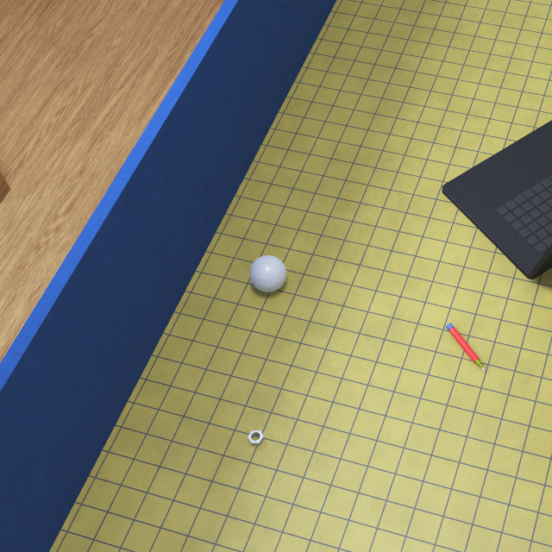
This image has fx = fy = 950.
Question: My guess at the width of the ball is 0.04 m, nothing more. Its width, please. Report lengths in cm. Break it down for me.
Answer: Depth ≈ 145.7 cm
Edge pixels: (249, 273), (285, 273)
Size in the image = 285 − 249 = 36 px
Physical size = depth × size in the image / focal length = 145.7 × 36 / 950 = 5.5 cm
